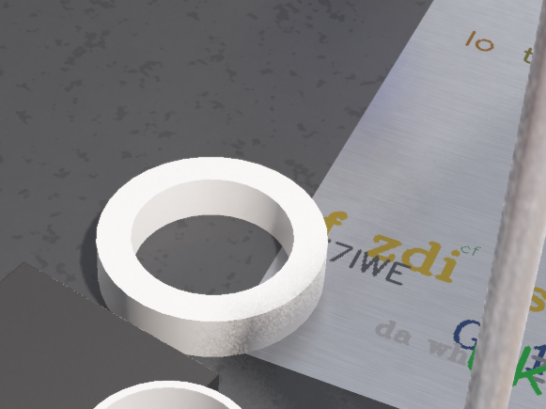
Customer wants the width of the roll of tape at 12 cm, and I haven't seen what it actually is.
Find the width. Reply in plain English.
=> Something like 10.5 cm.
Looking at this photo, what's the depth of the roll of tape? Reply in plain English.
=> Maybe 73.2 cm.
